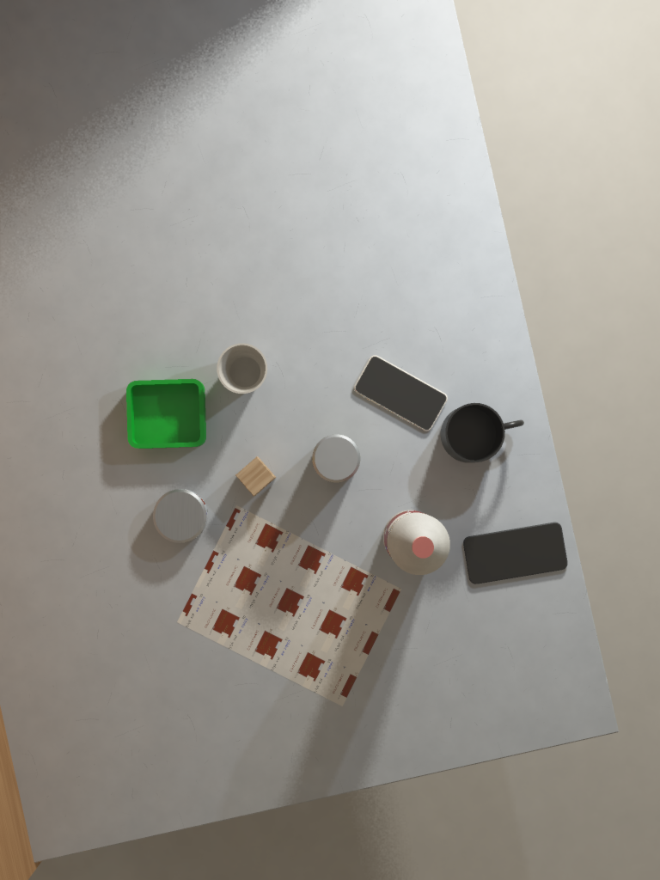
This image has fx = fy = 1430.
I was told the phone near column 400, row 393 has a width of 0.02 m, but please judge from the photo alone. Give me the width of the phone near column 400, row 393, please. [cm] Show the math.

Depth ≈ 229.0 cm
Opposite edges: (390, 411), (410, 375)
Apparent size = √((410 - 390)² + (411 - 375)²) = 41 px
Real size = depth · apparent size / focal length = 229.0 · 41 / 1430 = 6.6 cm
